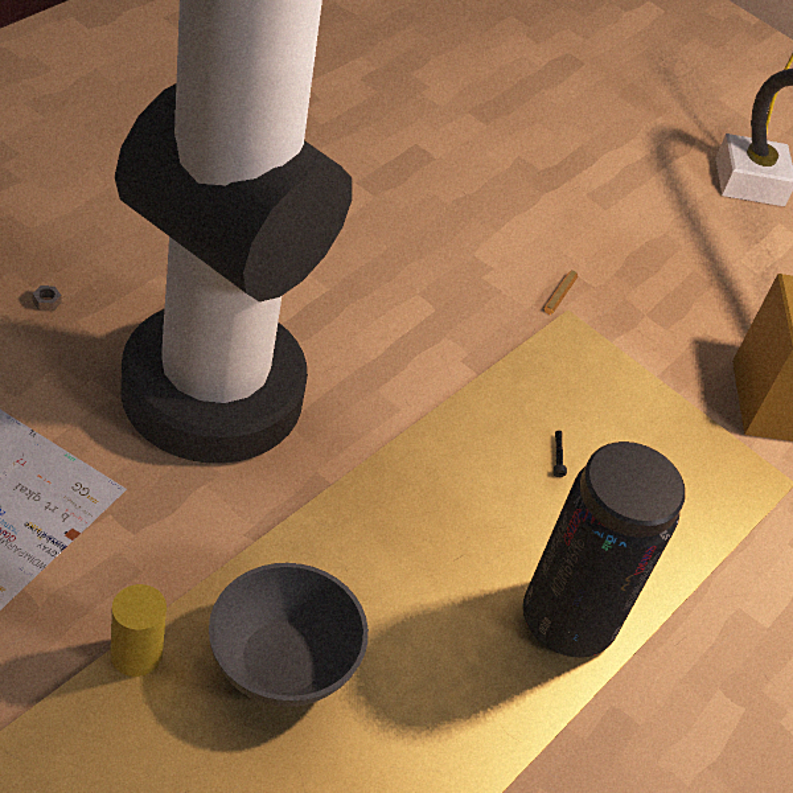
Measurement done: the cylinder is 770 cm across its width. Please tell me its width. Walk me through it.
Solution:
770 cm can't be right, so I'll go by the picture.
Distance from the camera: about 76.0 cm
Opposite edges: (111, 629), (162, 631)
Size in pixels = sqrt((162 - 111)^2 + (631 - 629)^2) = 51 px
Focal length: about 1390 px
Physical size = distance from the camera * size in pixels / focal length = 76.0 * 51 / 1390 = 2.8 cm
